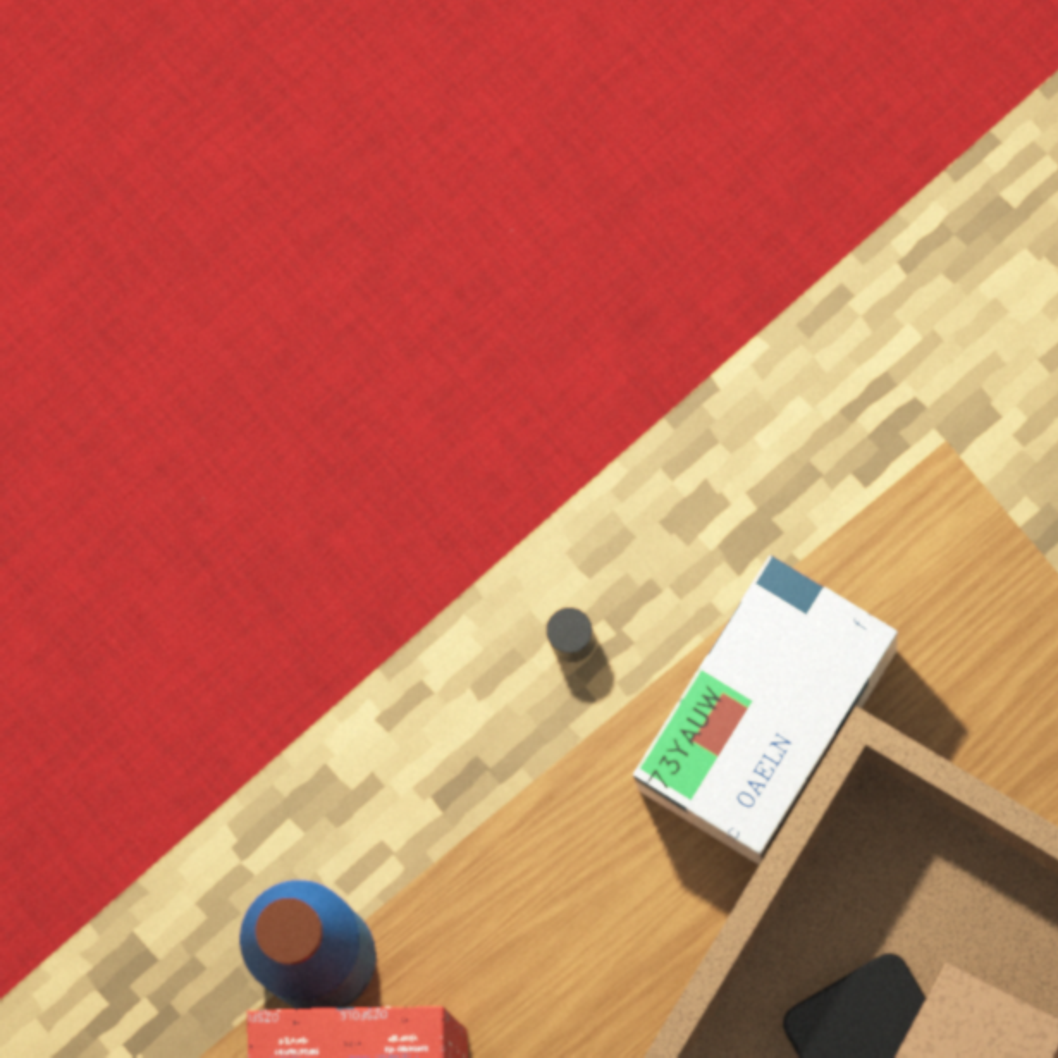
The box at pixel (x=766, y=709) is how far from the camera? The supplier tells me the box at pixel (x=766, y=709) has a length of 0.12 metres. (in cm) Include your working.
Physical size ≈ 12.0 cm, as given
Edge pixels: (695, 824), (837, 596)
Apparent size = sqrt((837 - 695)^2 + (824 - 596)^2) = 269 px
Focal length ≈ 6140 px
Depth = focal length * physical size / apparent size = 6140 * 12.0 / 269 = 273.9 cm
